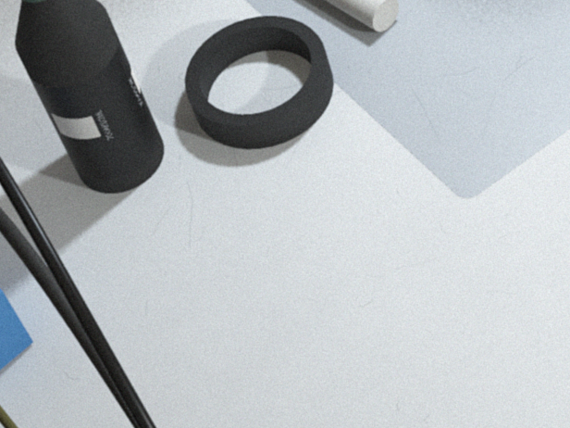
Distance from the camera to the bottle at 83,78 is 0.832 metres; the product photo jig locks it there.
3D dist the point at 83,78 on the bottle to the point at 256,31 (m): 0.128
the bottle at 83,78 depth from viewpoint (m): 0.832
